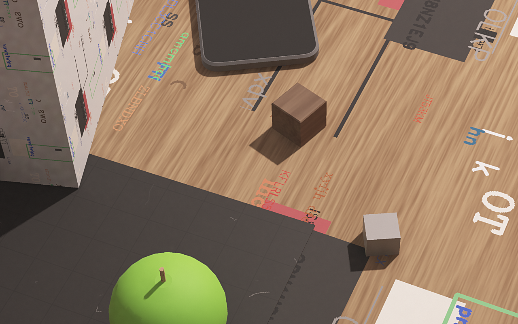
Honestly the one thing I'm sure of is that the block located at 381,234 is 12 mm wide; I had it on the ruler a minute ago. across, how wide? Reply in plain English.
In reality, the block located at 381,234 is 12 mm wide.
